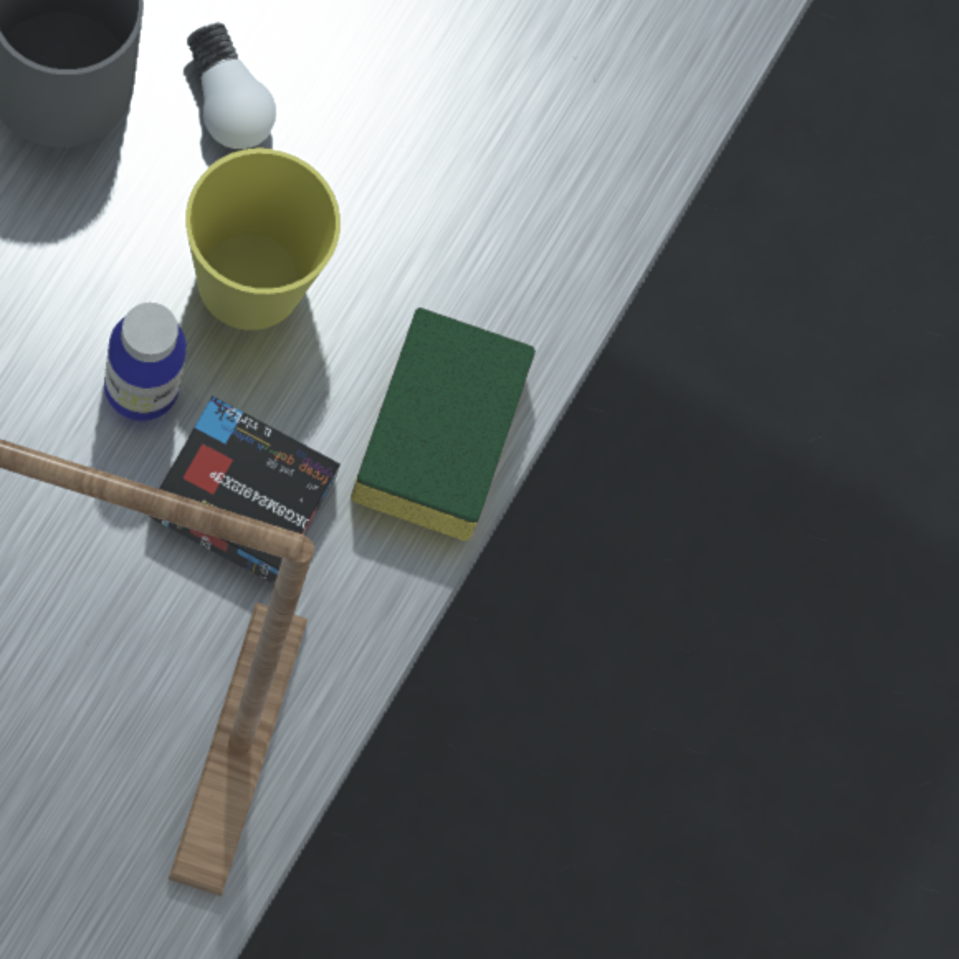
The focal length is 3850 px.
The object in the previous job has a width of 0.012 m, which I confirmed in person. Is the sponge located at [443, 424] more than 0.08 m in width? no
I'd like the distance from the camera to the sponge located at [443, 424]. 2.12 m
